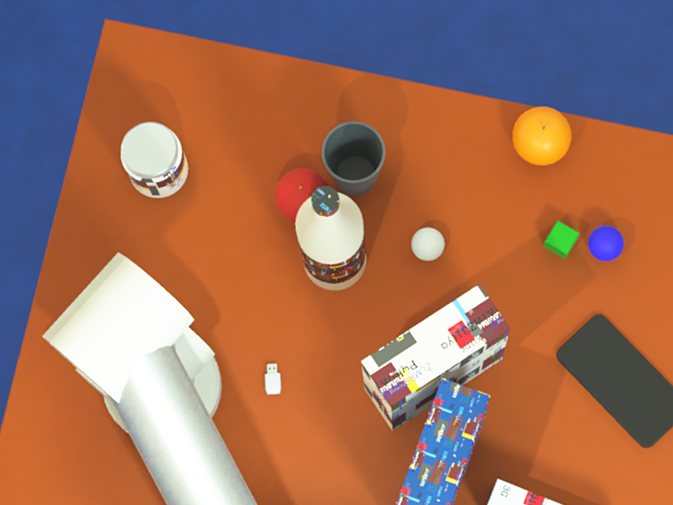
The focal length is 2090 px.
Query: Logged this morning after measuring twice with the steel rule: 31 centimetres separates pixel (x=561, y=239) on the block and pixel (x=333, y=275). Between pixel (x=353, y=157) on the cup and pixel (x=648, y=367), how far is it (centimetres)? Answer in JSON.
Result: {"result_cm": 48}
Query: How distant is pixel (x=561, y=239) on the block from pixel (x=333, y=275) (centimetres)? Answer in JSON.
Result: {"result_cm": 31}
